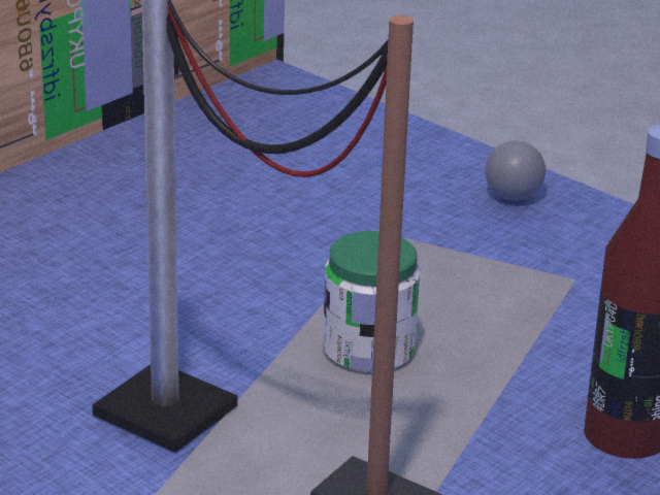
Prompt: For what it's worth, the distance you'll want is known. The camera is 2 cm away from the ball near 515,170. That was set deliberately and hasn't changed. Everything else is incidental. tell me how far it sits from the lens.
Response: That 2 cm doesn't fit this picture. I'd estimate 1.97 metres.

